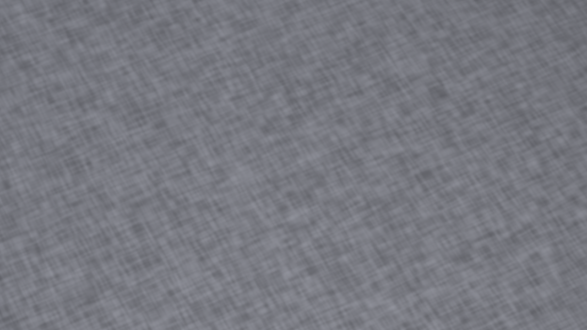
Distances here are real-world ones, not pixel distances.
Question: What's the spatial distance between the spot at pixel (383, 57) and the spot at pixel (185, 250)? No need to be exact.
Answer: About 0.3 m.

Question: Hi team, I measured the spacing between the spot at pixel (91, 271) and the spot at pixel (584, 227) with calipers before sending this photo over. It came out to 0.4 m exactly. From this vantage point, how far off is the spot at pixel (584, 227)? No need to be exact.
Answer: 1.7 m.

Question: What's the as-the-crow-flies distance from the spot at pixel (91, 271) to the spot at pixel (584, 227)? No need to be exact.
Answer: Straight line: 0.4 m.

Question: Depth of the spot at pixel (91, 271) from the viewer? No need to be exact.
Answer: Depth: 1.7 m.

